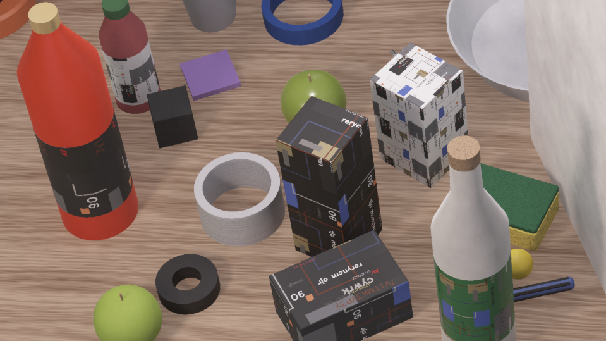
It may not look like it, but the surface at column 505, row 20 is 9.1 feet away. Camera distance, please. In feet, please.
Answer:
9.1 feet
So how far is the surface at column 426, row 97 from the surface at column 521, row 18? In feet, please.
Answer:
about 1.1 feet
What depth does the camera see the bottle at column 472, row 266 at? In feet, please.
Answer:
about 7.4 feet
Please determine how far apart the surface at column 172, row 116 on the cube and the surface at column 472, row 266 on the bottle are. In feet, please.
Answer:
about 1.8 feet
